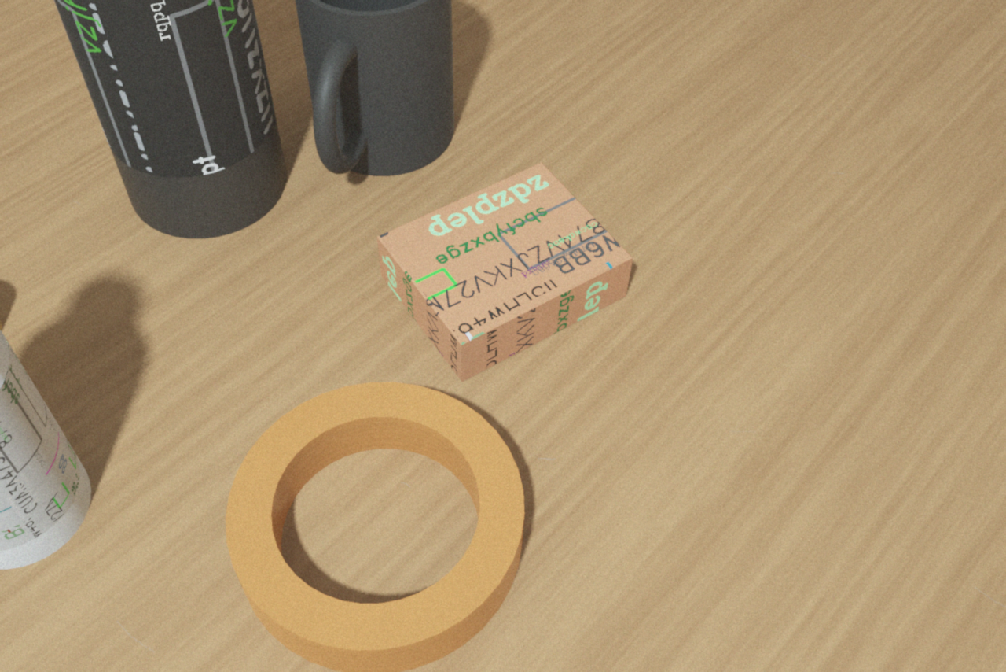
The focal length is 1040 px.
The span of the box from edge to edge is 0.092 m.
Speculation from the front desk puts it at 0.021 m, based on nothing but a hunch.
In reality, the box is 0.092 m wide.
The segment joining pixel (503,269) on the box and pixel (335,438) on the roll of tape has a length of 0.102 m.
